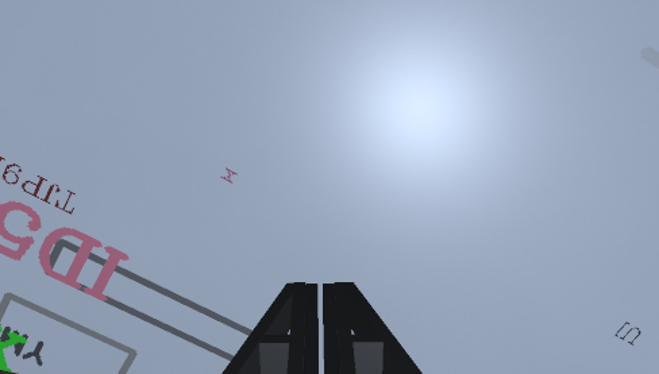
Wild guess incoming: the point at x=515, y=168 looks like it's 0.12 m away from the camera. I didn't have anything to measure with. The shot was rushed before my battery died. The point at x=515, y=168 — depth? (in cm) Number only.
11.3
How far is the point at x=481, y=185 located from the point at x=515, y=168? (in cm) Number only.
0.7
